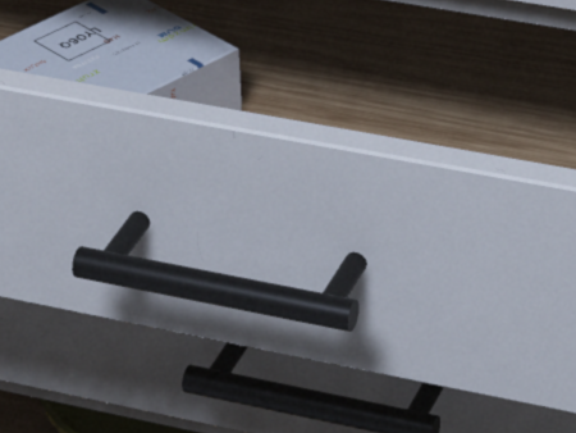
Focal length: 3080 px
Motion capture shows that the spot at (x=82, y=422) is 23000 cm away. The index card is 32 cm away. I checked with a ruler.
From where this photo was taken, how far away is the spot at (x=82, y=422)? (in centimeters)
I think there's been a mix-up: it looks like 138.7 cm, not 23000 cm.
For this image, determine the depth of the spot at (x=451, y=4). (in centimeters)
approximately 109.4 cm
